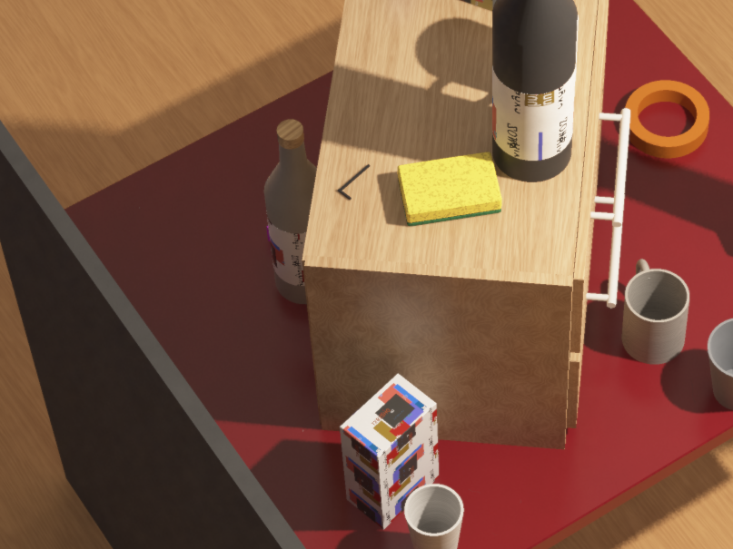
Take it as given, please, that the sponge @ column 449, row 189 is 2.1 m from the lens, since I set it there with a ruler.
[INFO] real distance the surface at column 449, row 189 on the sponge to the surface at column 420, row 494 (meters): 0.27
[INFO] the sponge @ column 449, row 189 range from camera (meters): 2.1
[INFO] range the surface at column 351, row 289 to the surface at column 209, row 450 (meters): 0.18
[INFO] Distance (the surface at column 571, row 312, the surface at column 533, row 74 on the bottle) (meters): 0.23
